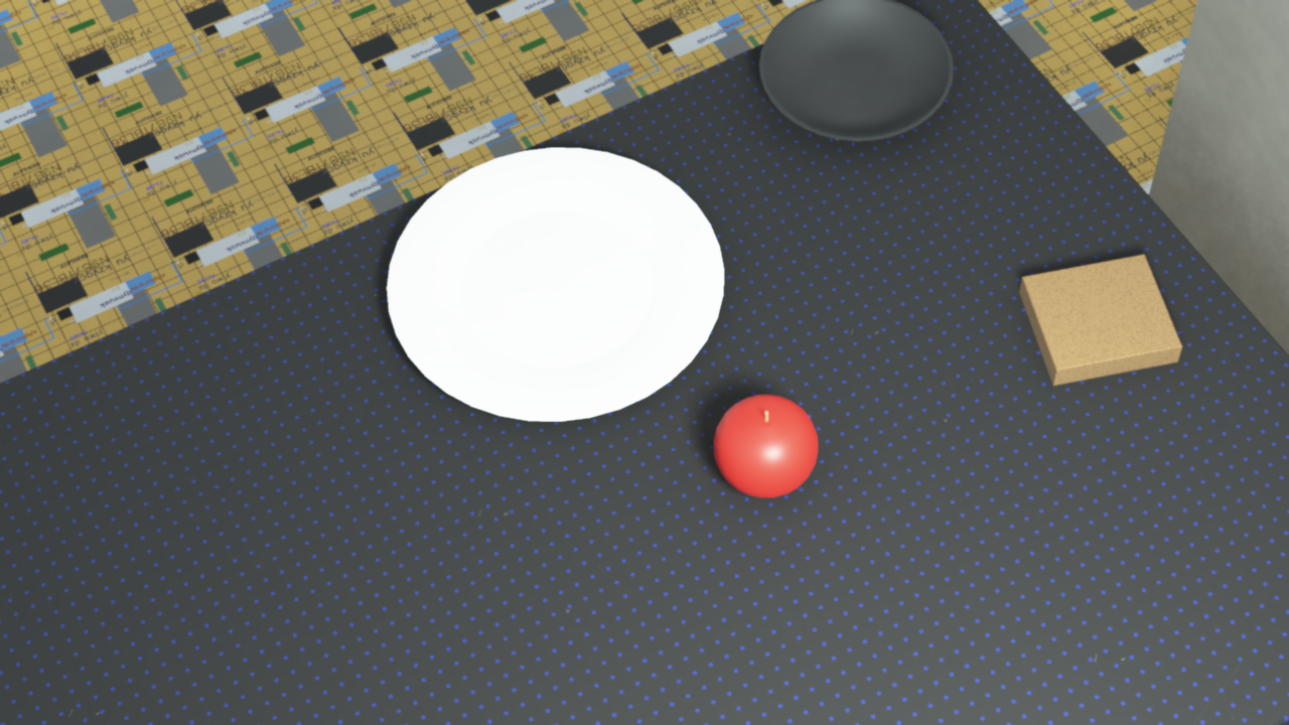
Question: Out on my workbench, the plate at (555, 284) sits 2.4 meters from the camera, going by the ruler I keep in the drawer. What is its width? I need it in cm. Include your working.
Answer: Distance = 240.0 cm (your figure)
Opposite edges: (388, 284), (722, 284)
Size in pixels = 722 - 388 = 334 px
Focal length: about 2290 px
Physical size = distance * size in pixels / focal length = 240.0 * 334 / 2290 = 35.0 cm
